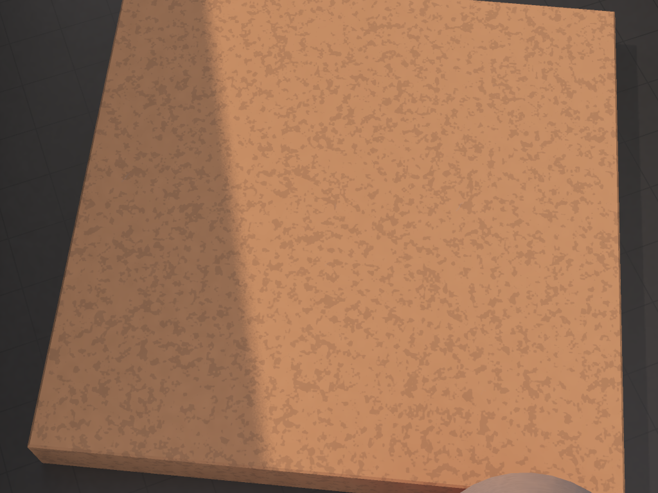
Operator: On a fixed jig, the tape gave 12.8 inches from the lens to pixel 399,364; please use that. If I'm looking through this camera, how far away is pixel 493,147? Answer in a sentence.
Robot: That's 14 inches.
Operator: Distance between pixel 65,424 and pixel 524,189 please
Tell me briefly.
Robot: Straight line: 6.2 inches.
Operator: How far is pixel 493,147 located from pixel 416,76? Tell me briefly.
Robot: Straight line: 1.4 inches.
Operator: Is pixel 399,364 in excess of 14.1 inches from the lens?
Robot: No
